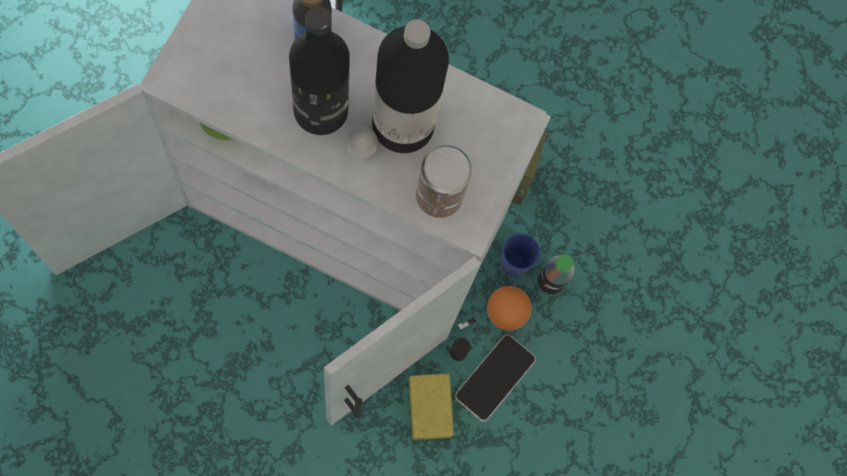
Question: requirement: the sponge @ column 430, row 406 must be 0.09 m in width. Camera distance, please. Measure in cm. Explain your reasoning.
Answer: Actual span ≈ 7.1 cm
Endpoints: (410, 408), (451, 405)
Span in the image = √((451 − 410)² + (408 − 405)²) = 41 px
Focal length ≈ 1270 px
Distance from the camera = focal length × actual span ÷ span in the image = 1270 × 7.1 ÷ 41 = 219.9 cm
